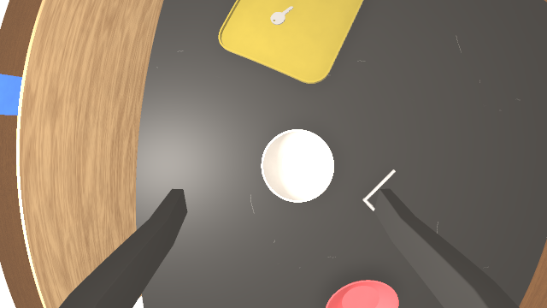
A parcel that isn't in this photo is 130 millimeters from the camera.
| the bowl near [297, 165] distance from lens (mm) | 408 |
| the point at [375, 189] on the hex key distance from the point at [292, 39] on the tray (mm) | 284 |
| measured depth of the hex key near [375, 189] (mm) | 383 |
